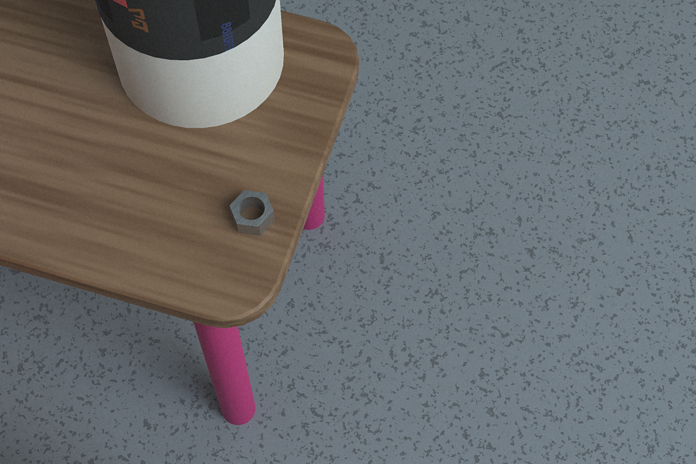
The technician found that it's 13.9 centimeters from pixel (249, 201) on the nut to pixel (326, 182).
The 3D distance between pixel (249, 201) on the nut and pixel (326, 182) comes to 13.9 centimeters.
